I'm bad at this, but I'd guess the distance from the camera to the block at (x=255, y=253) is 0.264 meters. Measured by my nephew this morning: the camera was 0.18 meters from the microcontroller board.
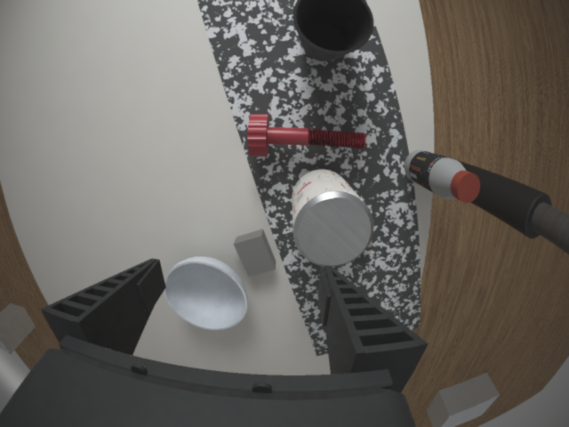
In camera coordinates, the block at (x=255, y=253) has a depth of 0.333 meters.
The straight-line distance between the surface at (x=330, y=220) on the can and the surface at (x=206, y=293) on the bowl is 0.257 meters.
